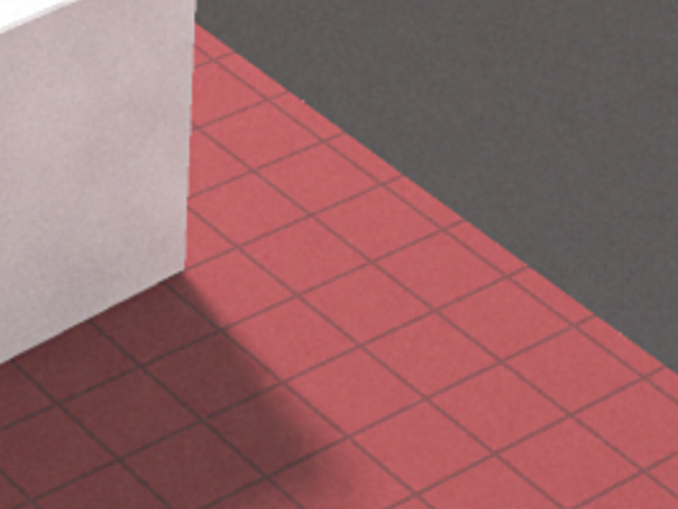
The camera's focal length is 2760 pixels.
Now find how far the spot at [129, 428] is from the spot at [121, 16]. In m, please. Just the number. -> 0.079
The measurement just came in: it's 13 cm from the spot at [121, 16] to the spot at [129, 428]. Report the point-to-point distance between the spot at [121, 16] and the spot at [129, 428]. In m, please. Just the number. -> 0.13
